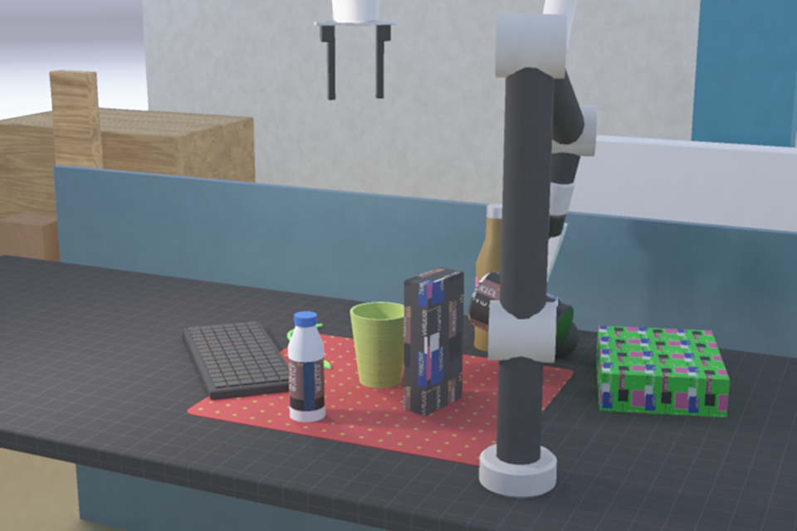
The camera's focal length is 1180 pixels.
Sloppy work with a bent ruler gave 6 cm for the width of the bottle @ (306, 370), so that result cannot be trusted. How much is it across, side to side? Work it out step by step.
Depth ≈ 157.8 cm
Opposite edges: (288, 367), (323, 366)
Apparent size = √((323 − 288)² + (367 − 366)²) = 35 px
Real size = depth × apparent size ÷ focal length = 157.8 × 35 ÷ 1180 = 4.7 cm
